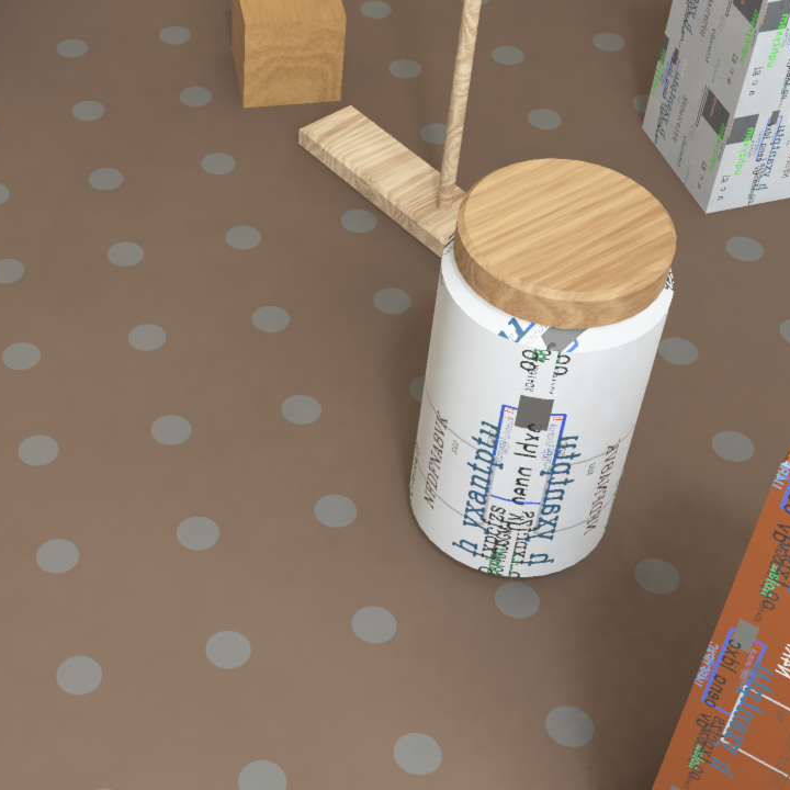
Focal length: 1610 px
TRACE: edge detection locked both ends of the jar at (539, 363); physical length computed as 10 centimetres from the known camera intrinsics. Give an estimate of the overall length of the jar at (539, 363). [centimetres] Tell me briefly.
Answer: The longest visible dimension of the jar at (539, 363) is 10 centimetres.
